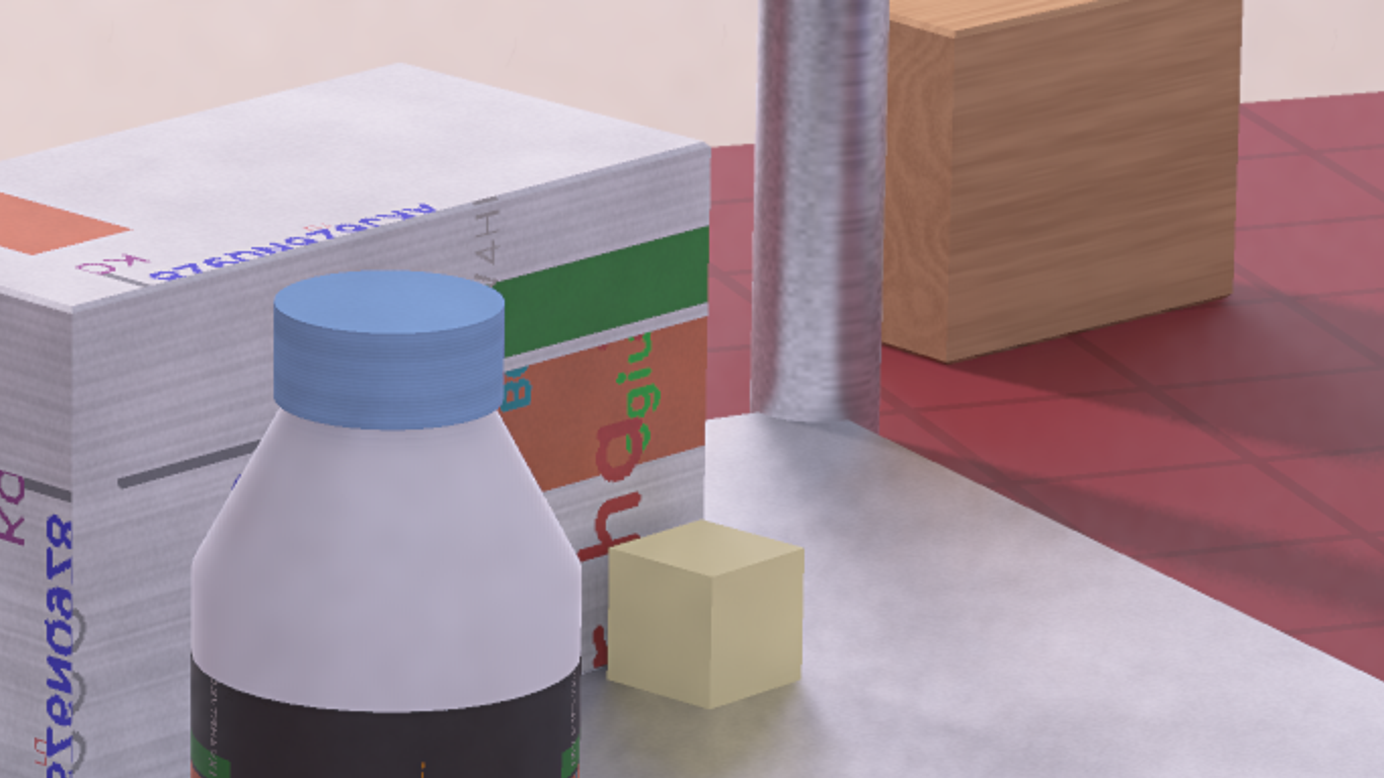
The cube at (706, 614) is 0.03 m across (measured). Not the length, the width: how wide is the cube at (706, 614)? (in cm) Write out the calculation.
True size ≈ 3.0 cm (from the question)
Answer: 3.0 cm
